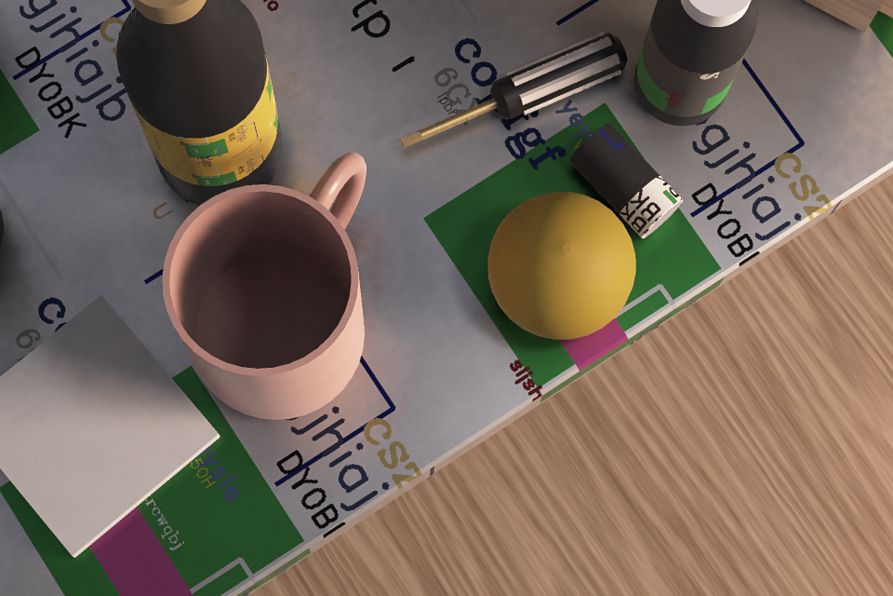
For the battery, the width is 25 millimetres.
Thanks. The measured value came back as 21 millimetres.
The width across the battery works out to 21 millimetres.
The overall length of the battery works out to 44 millimetres.
